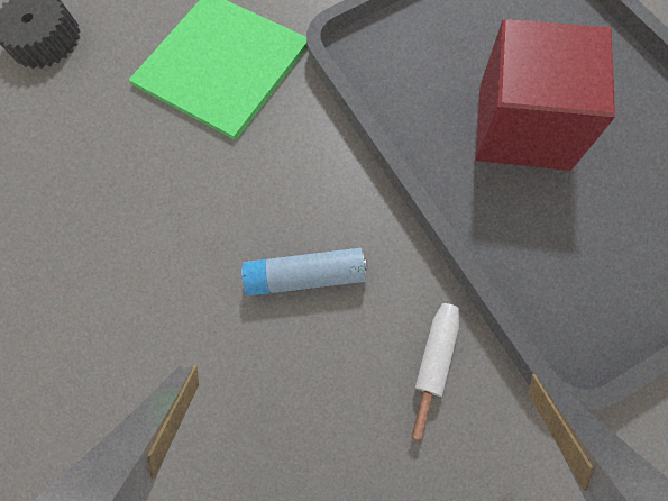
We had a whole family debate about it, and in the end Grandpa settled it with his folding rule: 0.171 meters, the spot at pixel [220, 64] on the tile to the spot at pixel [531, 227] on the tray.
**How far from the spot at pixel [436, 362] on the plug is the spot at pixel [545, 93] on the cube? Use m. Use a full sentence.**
Between the spot at pixel [545, 93] on the cube and the spot at pixel [436, 362] on the plug, the distance is 0.109 meters.

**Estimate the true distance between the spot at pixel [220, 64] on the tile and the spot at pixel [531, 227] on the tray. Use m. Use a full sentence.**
Taking depth into account, the spot at pixel [220, 64] on the tile and the spot at pixel [531, 227] on the tray are 0.171 meters apart.

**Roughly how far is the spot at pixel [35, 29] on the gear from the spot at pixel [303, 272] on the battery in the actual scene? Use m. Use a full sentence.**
From the spot at pixel [35, 29] on the gear to the spot at pixel [303, 272] on the battery it is 0.193 meters.

